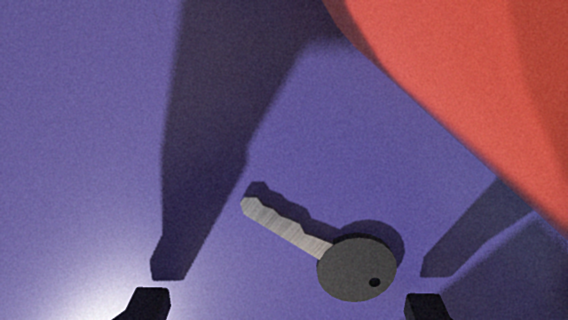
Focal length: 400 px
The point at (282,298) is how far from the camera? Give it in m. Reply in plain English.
Roughly 0.14 m.

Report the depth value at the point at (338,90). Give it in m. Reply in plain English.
The camera is 0.11 m from the point at (338,90).

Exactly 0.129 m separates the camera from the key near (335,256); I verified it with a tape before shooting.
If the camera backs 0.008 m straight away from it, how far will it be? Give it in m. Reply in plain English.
That comes to 0.137 m.

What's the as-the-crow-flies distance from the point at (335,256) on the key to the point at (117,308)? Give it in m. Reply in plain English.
Straight line: 0.08 m.

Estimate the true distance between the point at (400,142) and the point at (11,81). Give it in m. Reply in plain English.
0.11 m

